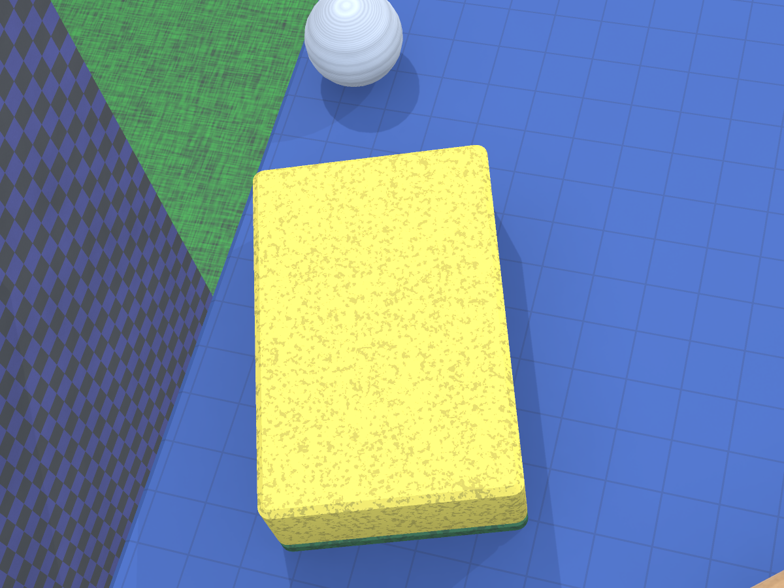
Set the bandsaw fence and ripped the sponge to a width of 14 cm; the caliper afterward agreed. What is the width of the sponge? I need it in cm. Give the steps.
True span = 14.0 cm (given)
No estimate is needed, so the answer is 14.0 cm.
